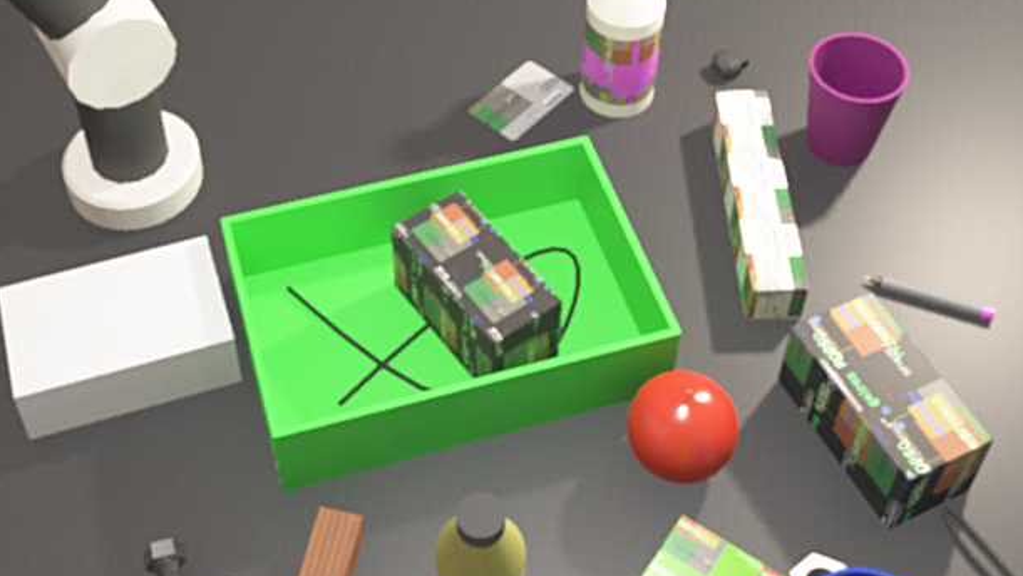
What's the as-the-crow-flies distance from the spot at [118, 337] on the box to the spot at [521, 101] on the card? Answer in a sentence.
It comes to 428 mm.
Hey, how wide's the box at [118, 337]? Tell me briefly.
The box at [118, 337]: about 113 mm.
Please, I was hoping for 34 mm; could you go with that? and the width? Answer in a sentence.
I'd estimate 113 mm.
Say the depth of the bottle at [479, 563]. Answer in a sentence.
The depth is 907 mm.
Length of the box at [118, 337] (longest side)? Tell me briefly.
About 160 mm.
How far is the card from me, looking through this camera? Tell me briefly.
Approximately 1350 mm.
